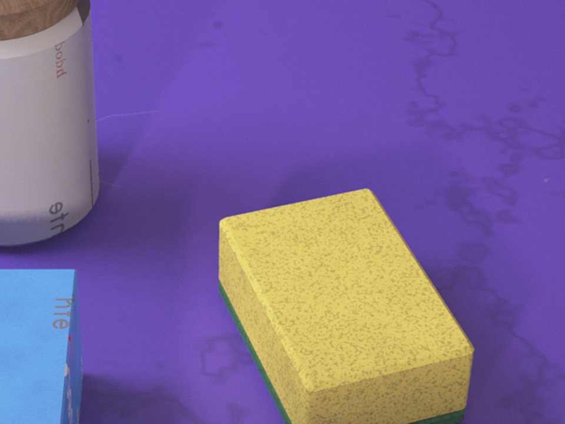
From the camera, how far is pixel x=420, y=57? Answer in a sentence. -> In camera coordinates, pixel x=420, y=57 has a depth of 83.6 centimeters.
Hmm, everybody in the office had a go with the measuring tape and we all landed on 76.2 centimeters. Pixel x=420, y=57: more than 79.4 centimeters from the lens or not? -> No
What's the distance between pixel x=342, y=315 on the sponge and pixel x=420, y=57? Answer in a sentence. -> The vector from pixel x=342, y=315 on the sponge to pixel x=420, y=57 has a length of 22.2 centimeters.
